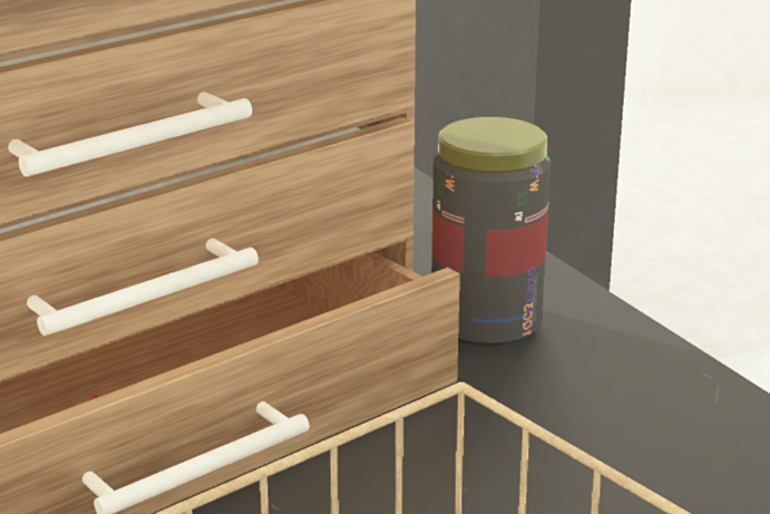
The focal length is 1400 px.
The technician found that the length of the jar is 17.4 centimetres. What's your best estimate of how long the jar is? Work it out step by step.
Actual span ~ 17.4 cm, as given
Answer: 17.4 cm
